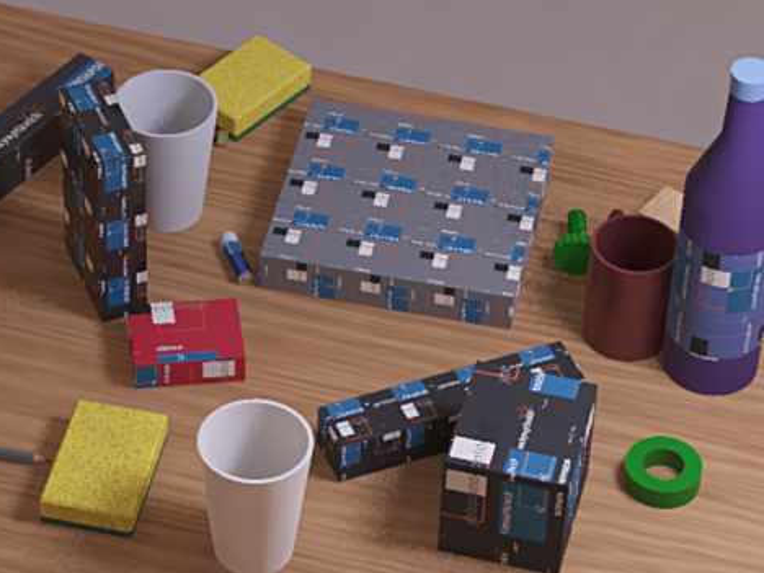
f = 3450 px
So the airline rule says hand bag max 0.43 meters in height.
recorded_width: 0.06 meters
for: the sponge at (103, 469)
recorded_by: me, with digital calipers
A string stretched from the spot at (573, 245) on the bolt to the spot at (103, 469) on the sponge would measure 0.35 meters.
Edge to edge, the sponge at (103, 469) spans 0.06 meters.
